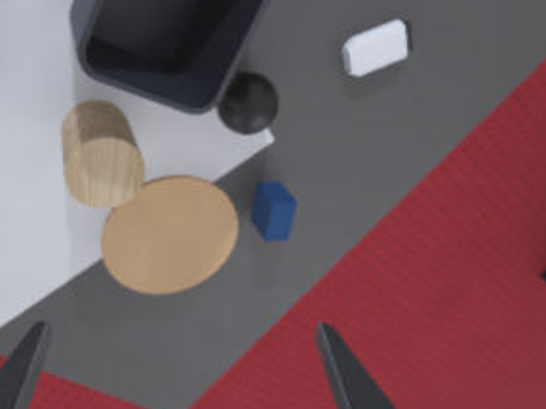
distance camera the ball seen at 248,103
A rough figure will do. 28cm
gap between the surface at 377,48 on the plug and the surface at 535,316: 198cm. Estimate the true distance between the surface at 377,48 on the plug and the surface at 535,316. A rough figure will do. 198cm
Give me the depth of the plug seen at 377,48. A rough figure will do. 33cm
